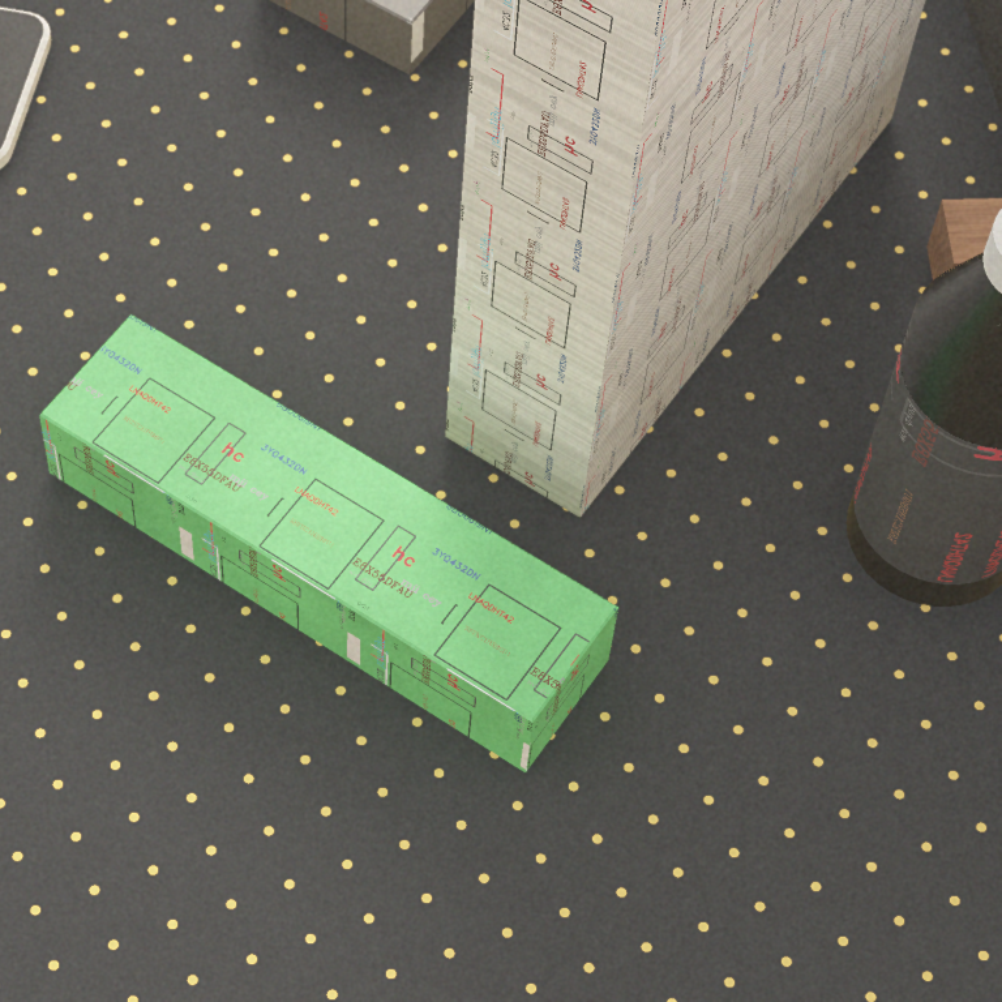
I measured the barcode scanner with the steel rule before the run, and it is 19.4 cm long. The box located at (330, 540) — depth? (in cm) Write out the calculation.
Real size ≈ 19.1 cm
Edges: (75, 377), (581, 696)
Size in the image = √((581 - 75)² + (696 - 377)²) = 598 px
Focal length ≈ 2630 px
Depth = focal length · real size / size in the image = 2630 · 19.1 / 598 = 84.0 cm
